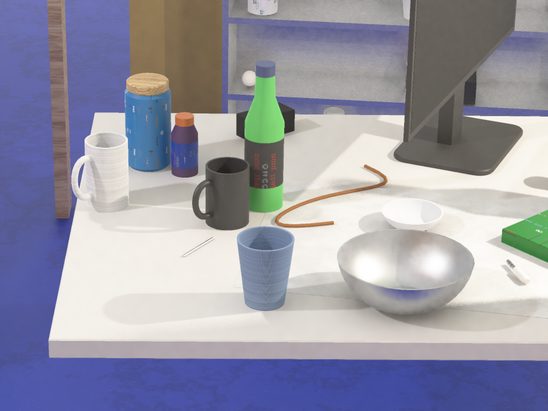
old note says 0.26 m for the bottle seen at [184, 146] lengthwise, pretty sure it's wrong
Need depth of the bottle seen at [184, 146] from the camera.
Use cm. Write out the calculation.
True size ≈ 10.4 cm
Edge pixels: (184, 112), (184, 177)
Size in pixels = 177 - 112 = 65 px
Focal length ≈ 1740 px
Depth = focal length · true size / size in pixels = 1740 · 10.4 / 65 = 278.4 cm
